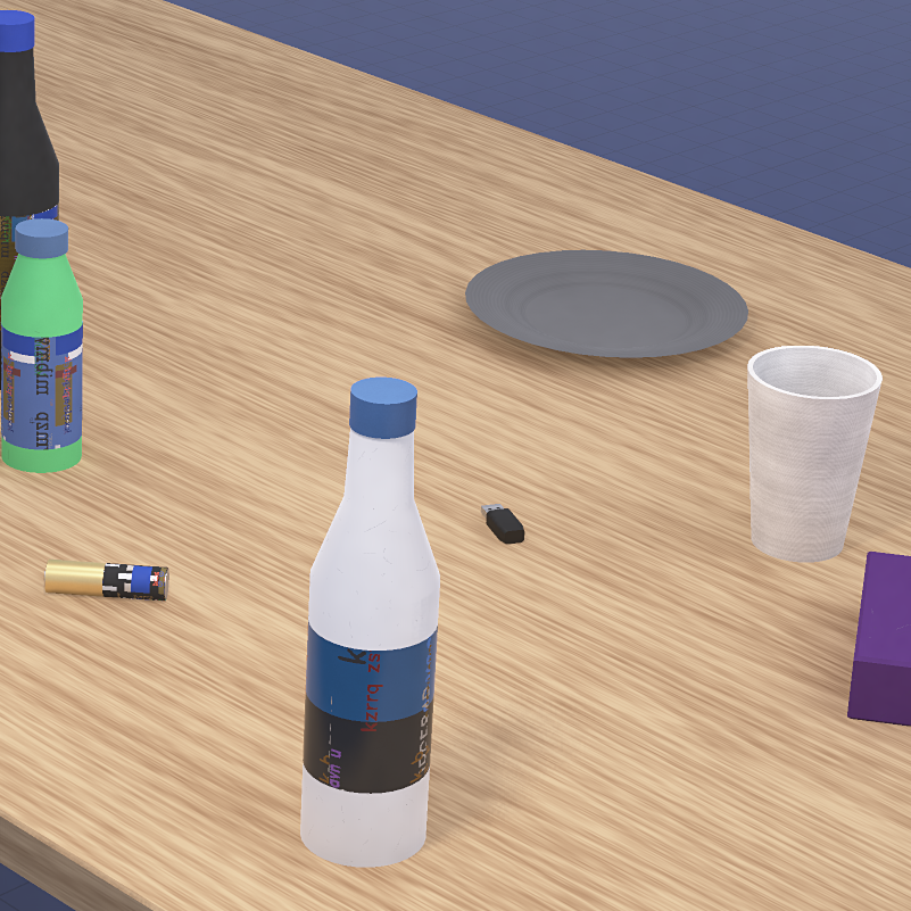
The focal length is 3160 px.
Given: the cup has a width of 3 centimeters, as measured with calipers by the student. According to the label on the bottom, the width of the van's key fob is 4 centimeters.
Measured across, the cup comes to 3 centimeters.
